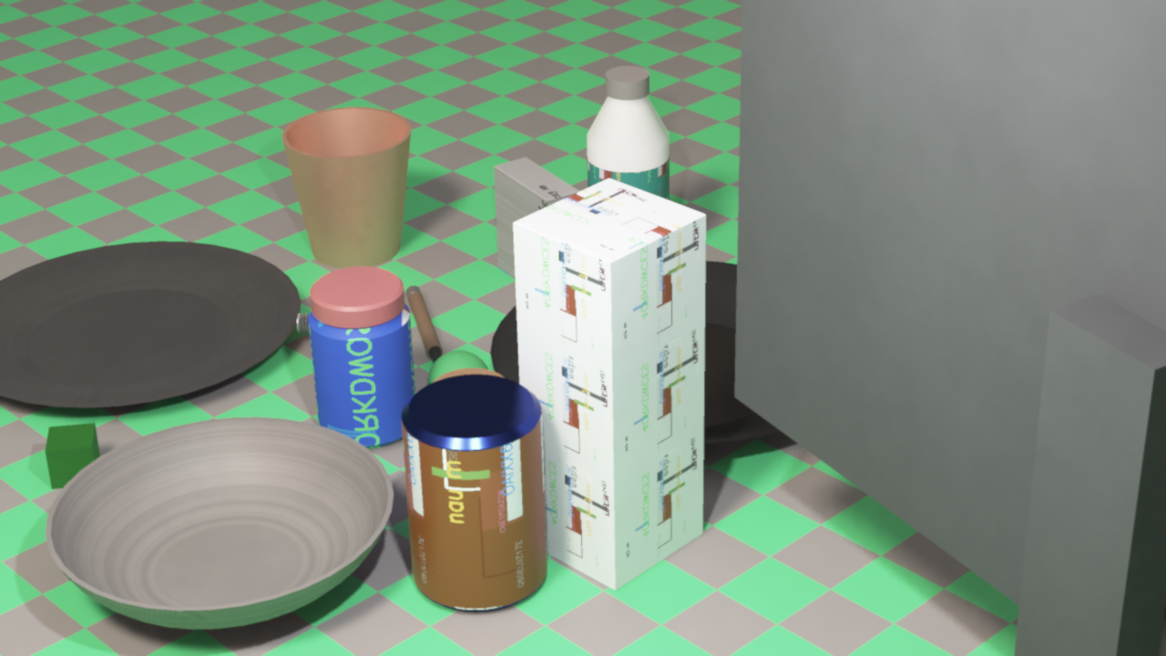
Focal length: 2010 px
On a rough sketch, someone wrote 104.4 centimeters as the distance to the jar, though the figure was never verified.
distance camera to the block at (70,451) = 118.6 centimeters
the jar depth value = 119 centimeters
